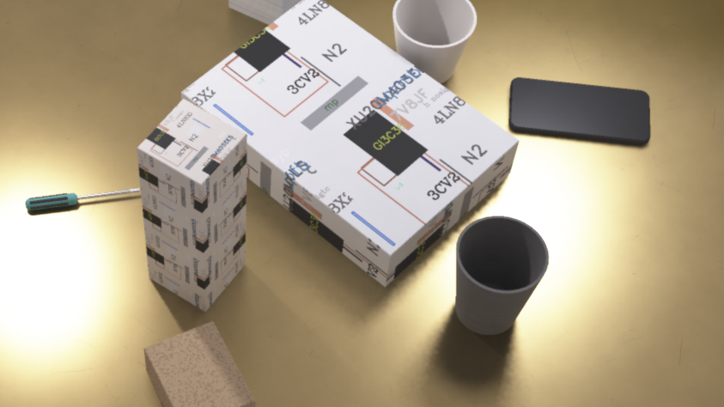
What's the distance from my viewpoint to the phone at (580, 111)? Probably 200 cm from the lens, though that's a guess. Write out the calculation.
Physical span ≈ 15.1 cm
Edge pixels: (509, 103), (649, 118)
Apparent span = √((649 - 509)² + (118 - 103)²) = 141 px
Focal length ≈ 1410 px
Depth = focal length · physical span / apparent span = 1410 · 15.1 / 141 = 151.0 cm
